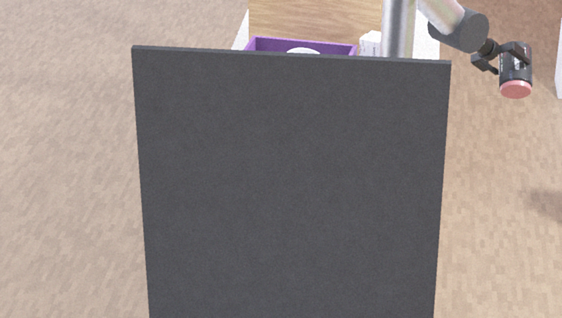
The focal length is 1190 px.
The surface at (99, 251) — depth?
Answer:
Its depth is about 4.25 m.
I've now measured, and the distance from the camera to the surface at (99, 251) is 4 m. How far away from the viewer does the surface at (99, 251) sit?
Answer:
That's 4 m.
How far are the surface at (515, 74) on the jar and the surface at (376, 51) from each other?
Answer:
It comes to 0.37 m.
